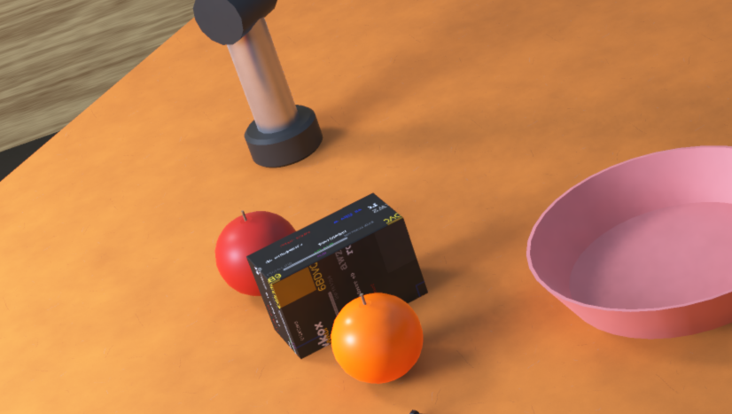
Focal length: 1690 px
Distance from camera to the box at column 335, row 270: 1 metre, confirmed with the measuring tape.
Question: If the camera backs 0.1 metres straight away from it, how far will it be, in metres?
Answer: 1.1 metres.

